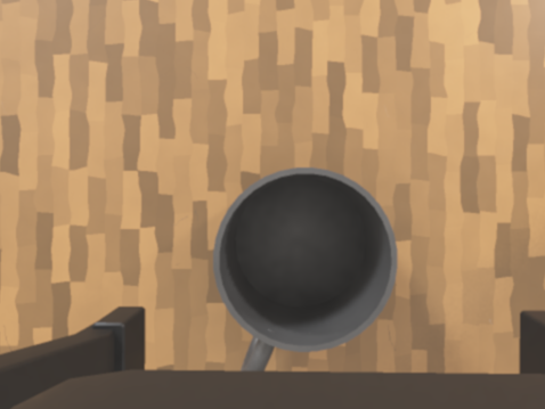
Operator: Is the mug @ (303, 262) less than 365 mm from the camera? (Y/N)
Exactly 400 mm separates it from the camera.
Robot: N
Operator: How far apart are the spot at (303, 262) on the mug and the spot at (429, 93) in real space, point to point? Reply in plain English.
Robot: I get 159 mm.
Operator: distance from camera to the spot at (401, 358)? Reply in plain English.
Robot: 405 mm from the camera.
